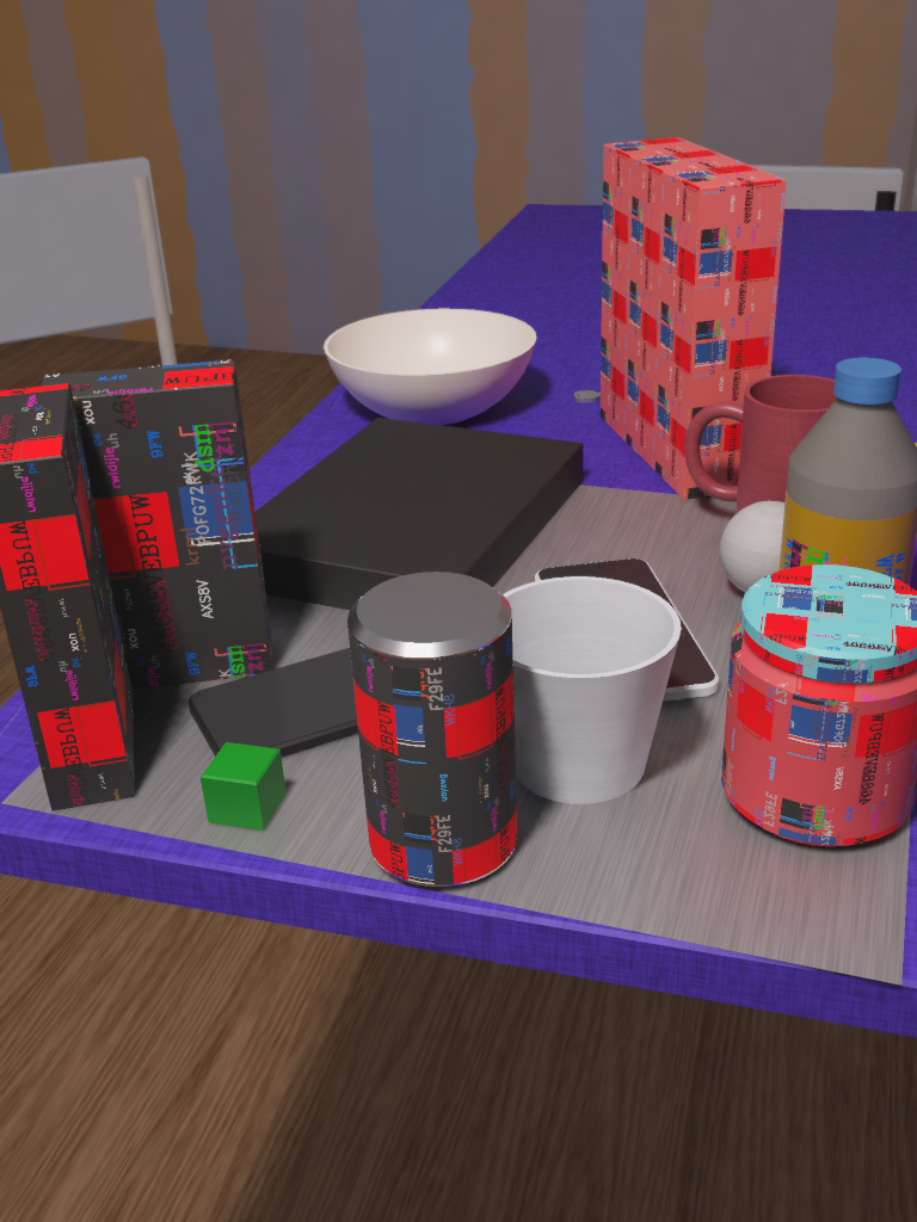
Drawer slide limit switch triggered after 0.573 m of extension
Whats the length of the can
About 0.133 m.
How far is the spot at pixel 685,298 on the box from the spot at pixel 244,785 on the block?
About 0.441 m.
